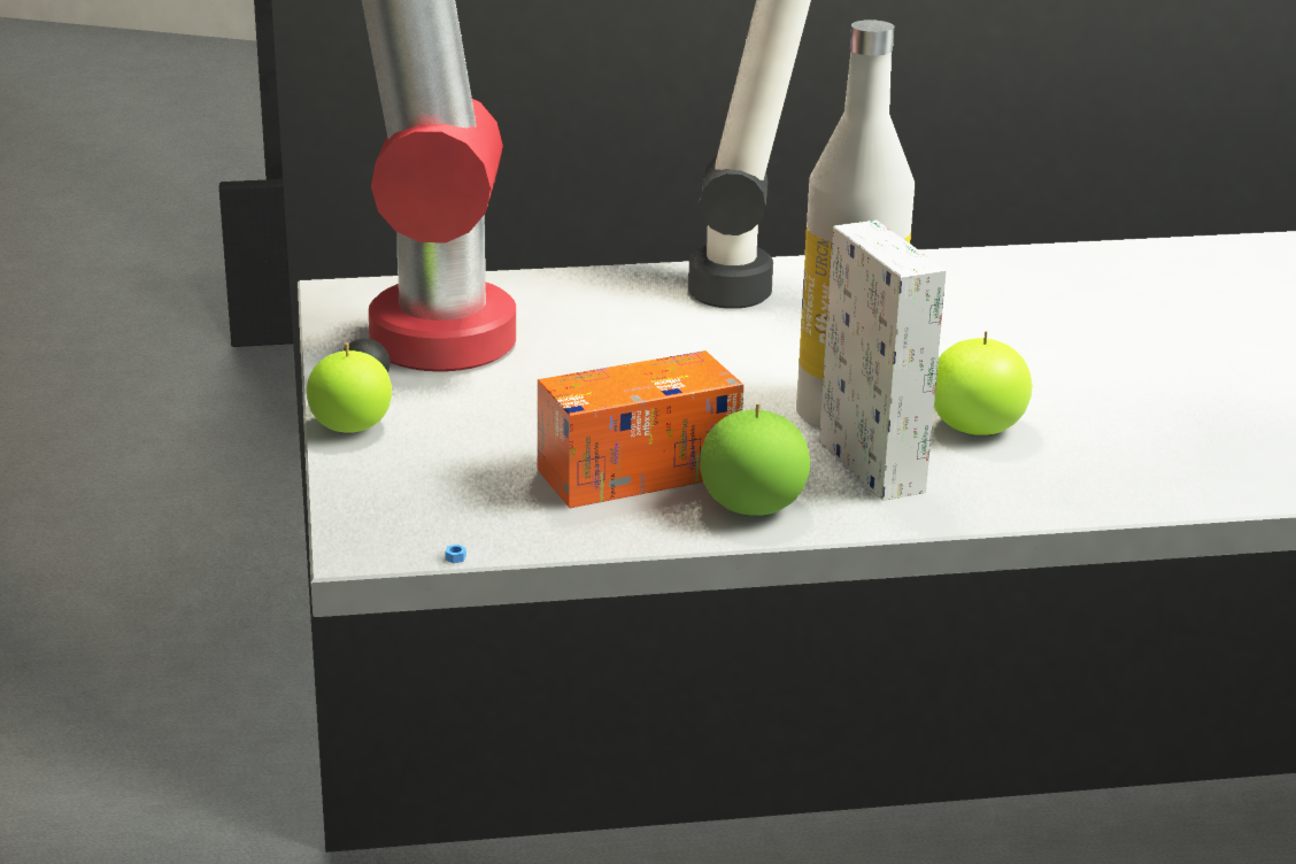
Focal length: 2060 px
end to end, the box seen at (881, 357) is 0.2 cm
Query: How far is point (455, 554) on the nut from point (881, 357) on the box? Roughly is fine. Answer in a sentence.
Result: They're about 0.3 metres apart.
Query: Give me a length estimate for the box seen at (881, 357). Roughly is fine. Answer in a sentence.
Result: That 0.2 cm doesn't fit this picture. I'd estimate 0.2 metres.
